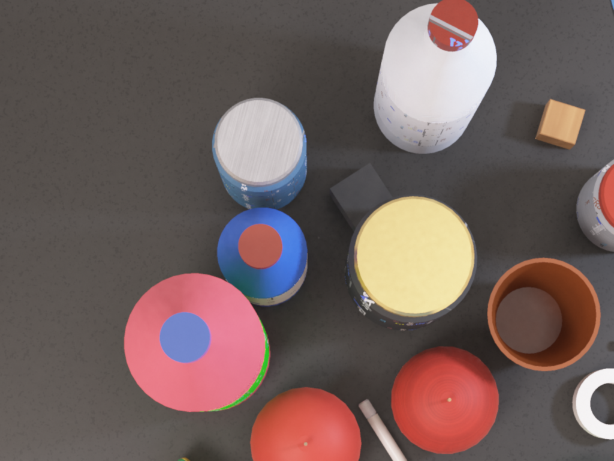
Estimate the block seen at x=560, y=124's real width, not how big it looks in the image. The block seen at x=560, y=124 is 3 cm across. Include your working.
Physical size = 3.0 cm (your figure)
No estimate is needed, so the answer is 3.0 cm.
